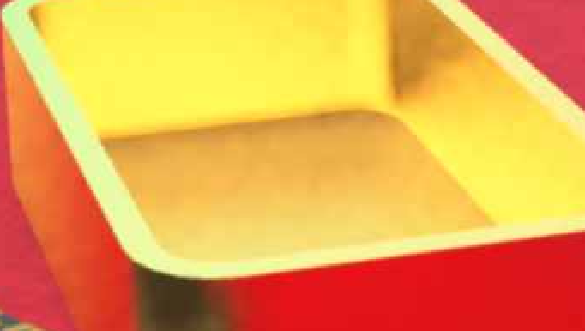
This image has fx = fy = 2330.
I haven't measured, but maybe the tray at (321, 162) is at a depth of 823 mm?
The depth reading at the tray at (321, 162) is 399 mm.
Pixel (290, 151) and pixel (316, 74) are 20 mm apart.
